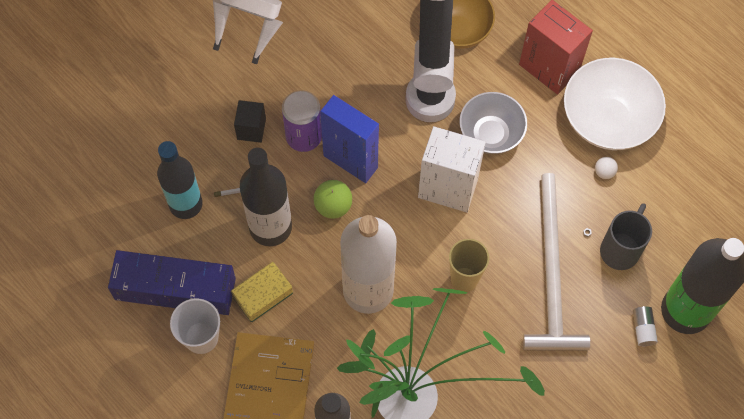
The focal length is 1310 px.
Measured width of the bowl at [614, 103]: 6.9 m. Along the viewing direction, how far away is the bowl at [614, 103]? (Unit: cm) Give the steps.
6.9 m can't be right, so I'll go by the picture.
True size ≈ 17.8 cm
Endpoints: (564, 103), (665, 103)
Size in the image = 665 - 564 = 101 px
Depth = focal length * true size / size in the image = 1310 * 17.8 / 101 = 230.9 cm
